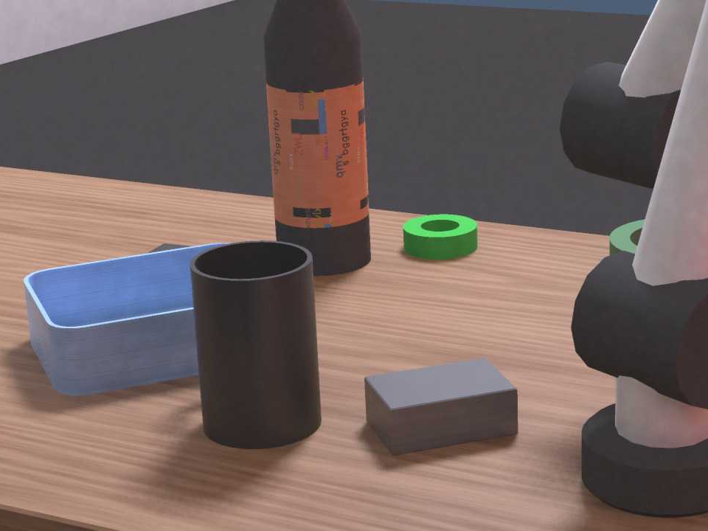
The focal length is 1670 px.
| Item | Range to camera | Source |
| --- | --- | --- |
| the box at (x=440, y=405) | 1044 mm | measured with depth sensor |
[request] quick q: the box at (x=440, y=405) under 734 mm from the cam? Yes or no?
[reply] No.
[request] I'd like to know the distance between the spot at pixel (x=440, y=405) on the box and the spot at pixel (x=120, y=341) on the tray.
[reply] 246 mm
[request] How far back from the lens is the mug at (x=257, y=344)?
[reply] The depth is 1041 mm.
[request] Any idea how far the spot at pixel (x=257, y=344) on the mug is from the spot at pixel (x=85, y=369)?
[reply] 170 mm
